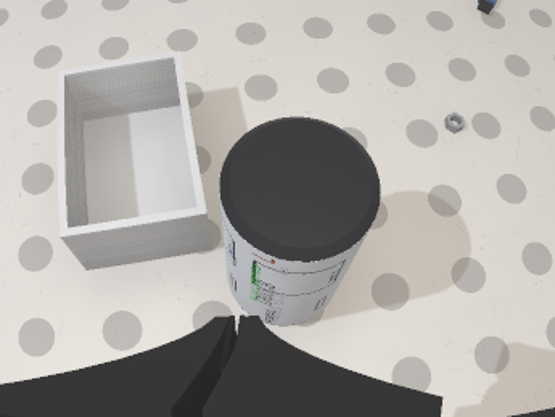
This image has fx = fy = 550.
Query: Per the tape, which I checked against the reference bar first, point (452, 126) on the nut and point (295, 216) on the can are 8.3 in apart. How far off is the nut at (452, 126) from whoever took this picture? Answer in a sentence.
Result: The camera sees the nut at (452, 126) at a depth of 14.7 in.
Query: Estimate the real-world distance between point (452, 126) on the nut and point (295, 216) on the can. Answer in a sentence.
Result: The vector from point (452, 126) on the nut to point (295, 216) on the can has a length of 8.3 in.
